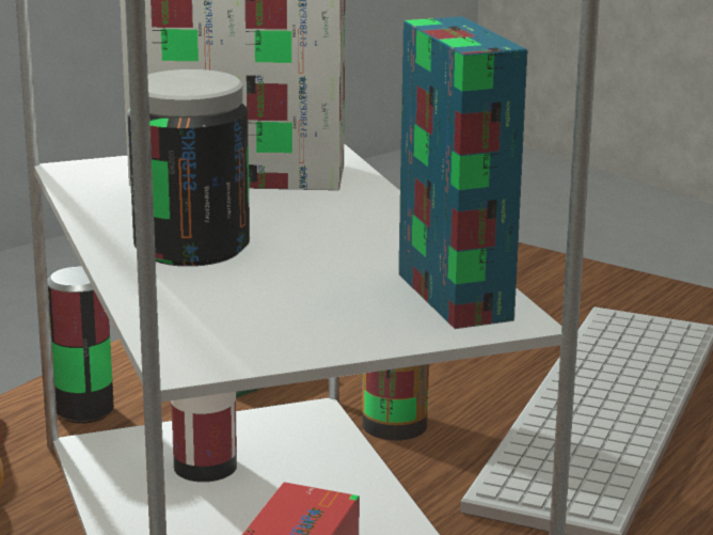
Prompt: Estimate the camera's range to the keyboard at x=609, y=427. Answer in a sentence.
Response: The range from the camera to the keyboard at x=609, y=427 is 53.3 inches.

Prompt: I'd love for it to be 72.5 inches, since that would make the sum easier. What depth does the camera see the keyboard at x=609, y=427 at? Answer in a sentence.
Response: Relative to the camera, the keyboard at x=609, y=427 sits at a depth of 53.3 inches.

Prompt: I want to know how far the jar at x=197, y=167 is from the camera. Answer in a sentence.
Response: Along the camera's viewing axis, the jar at x=197, y=167 is 39.9 inches out.

